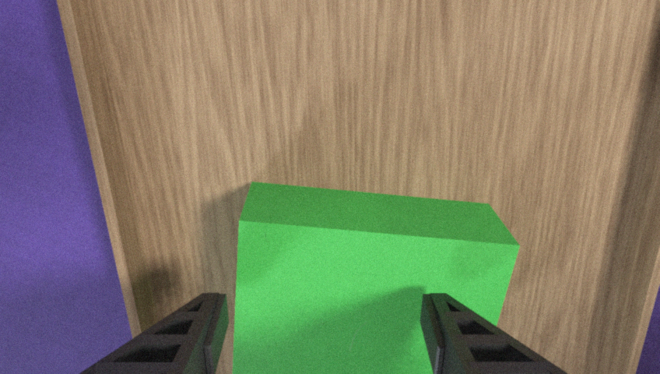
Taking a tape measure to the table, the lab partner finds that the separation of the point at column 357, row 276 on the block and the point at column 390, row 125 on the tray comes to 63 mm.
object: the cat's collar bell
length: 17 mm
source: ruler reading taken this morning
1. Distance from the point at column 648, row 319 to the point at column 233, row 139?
about 198 mm
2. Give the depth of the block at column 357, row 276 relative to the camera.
about 191 mm
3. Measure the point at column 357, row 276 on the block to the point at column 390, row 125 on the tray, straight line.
63 mm
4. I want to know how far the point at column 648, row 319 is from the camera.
about 223 mm
